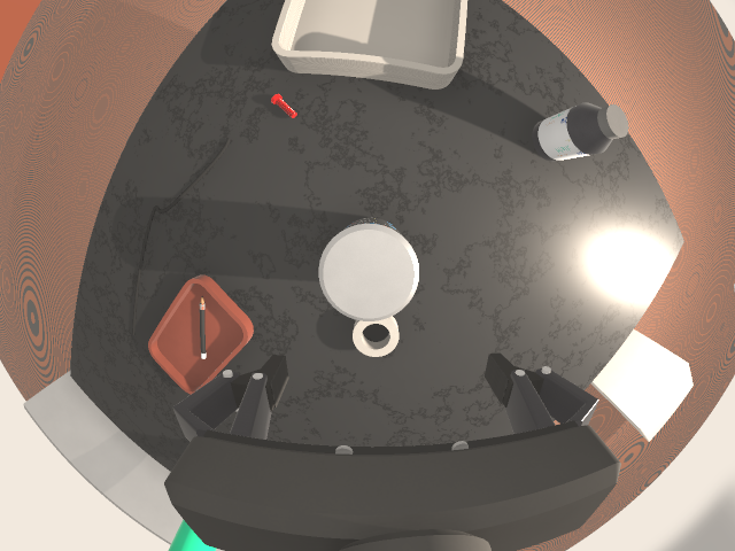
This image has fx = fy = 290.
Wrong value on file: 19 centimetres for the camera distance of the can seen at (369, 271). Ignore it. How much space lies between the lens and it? 20.8 centimetres
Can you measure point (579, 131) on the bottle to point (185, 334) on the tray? 51.6 centimetres
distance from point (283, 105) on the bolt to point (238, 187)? 10.6 centimetres
